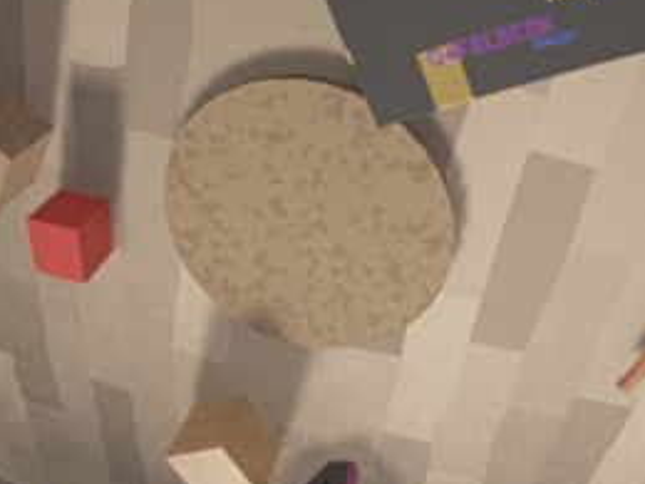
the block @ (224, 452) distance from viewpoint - 26 cm
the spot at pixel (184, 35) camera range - 21 cm
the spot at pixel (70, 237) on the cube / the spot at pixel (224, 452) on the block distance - 9 cm
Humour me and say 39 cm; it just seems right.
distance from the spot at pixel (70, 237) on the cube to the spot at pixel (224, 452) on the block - 9 cm
